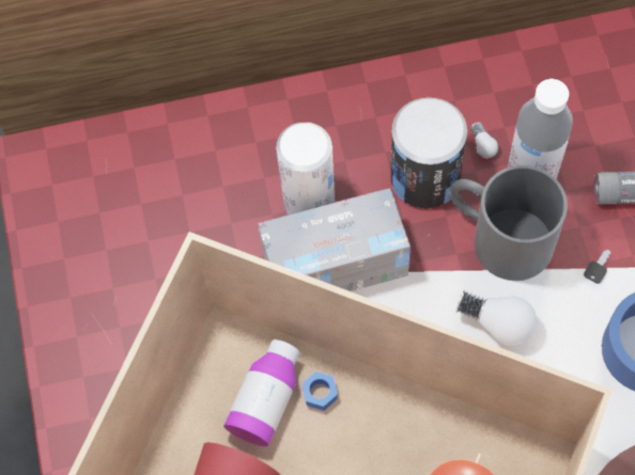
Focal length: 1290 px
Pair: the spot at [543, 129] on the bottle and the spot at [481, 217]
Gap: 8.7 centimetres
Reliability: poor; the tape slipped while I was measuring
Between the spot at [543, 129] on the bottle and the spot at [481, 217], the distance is 10.3 centimetres.
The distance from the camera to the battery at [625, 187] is 132.2 centimetres.
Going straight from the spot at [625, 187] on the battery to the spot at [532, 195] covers 10 centimetres.
